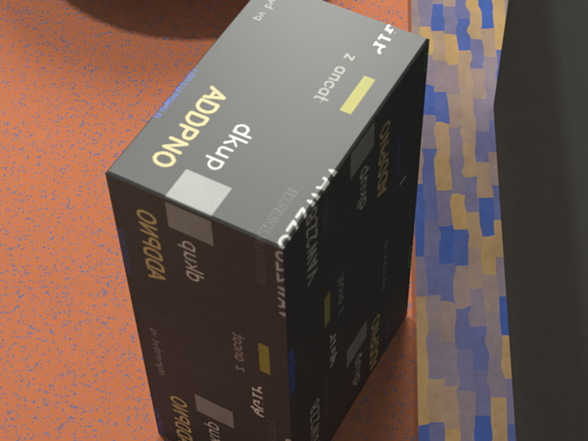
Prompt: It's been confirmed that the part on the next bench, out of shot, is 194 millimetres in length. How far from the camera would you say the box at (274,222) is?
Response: roughly 383 millimetres

